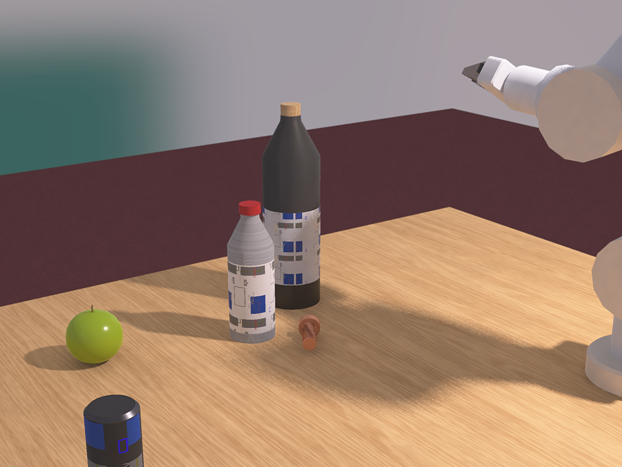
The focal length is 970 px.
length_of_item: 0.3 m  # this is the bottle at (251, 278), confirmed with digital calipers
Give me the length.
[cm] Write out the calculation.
True span = 30.0 cm (given)
There's nothing to calculate: the length is 30.0 cm.
